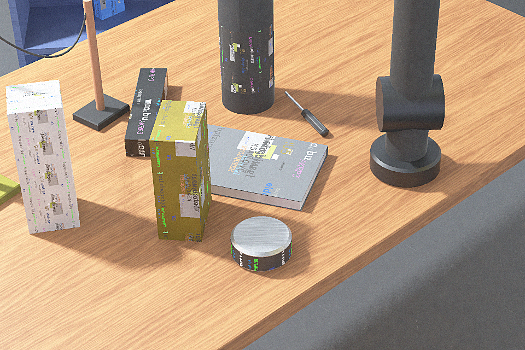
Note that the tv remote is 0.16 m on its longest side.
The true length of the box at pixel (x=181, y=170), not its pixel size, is 0.2 m.
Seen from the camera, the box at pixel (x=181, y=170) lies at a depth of 1.52 m.
